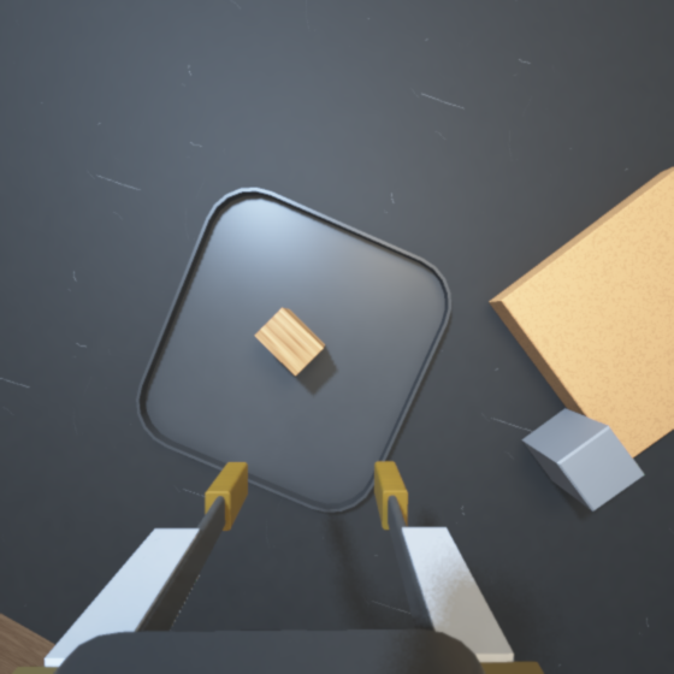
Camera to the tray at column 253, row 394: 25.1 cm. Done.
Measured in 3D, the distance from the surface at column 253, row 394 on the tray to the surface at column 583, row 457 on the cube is 24 cm.
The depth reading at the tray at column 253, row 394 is 25.1 cm.
